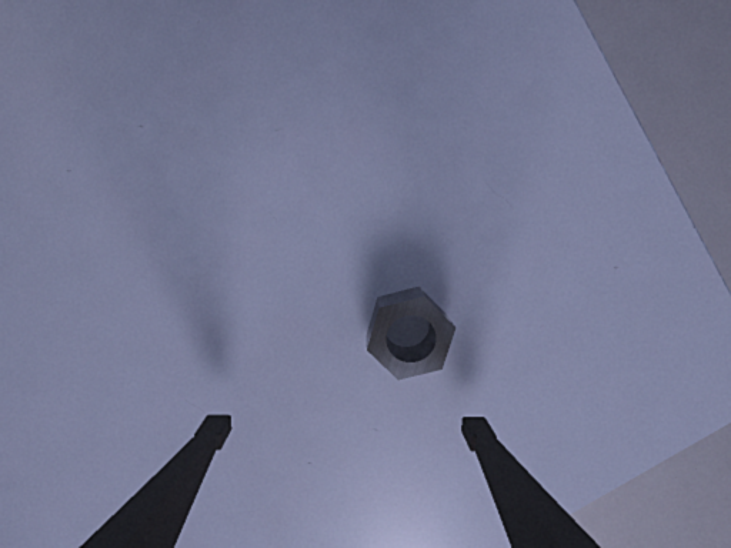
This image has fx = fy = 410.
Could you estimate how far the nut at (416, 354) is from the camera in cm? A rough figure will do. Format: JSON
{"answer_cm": 17}
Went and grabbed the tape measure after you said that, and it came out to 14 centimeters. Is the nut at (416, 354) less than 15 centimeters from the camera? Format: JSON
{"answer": true}
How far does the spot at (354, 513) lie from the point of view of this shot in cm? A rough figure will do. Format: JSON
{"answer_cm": 16}
